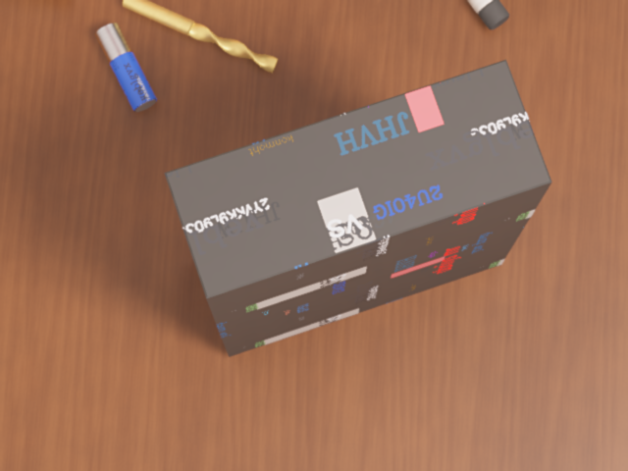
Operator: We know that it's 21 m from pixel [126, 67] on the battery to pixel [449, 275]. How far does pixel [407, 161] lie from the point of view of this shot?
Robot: Approx. 79cm
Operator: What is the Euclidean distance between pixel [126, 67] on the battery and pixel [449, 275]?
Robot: About 21cm, going by the photo. Is 21 m a typo?
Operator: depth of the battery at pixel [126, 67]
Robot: Approx. 100cm
